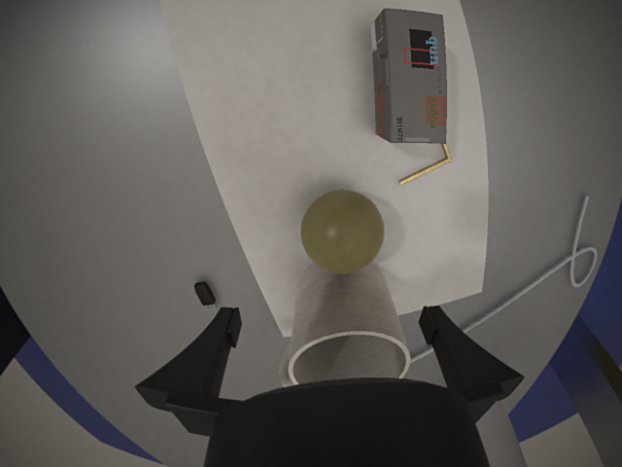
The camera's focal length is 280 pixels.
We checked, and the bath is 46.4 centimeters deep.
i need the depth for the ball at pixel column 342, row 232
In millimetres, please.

About 158 mm.

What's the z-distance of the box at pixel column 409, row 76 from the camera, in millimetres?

About 127 mm.

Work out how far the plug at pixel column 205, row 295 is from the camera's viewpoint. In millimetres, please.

About 241 mm.

